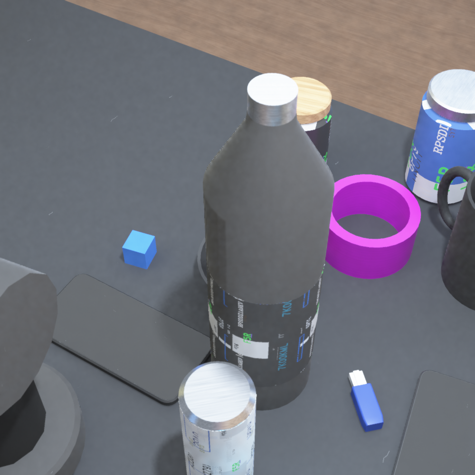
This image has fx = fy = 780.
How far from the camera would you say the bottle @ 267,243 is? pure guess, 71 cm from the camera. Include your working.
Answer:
True span ≈ 8.4 cm
Endpoints: (205, 241), (327, 241)
Span in pixels = 327 - 205 = 122 px
Distance = focal length · true span / span in pixels = 780 · 8.4 / 122 = 53.7 cm
